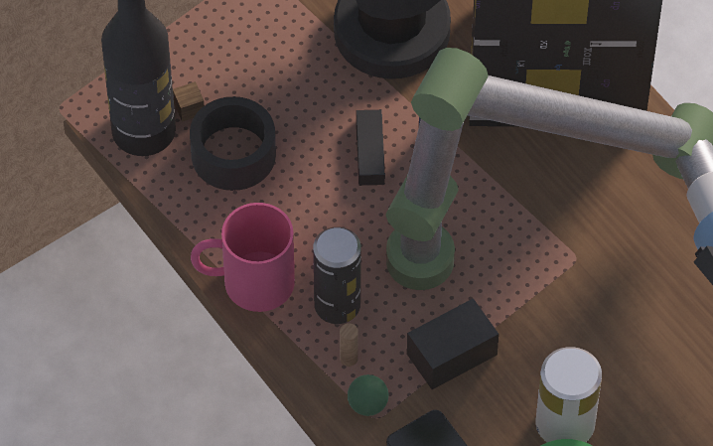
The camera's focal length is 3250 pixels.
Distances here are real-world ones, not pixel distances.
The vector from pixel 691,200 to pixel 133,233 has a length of 1.2 metres.
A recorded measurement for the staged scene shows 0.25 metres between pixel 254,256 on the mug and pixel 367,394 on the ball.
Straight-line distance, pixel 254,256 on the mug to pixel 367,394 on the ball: 0.25 metres.
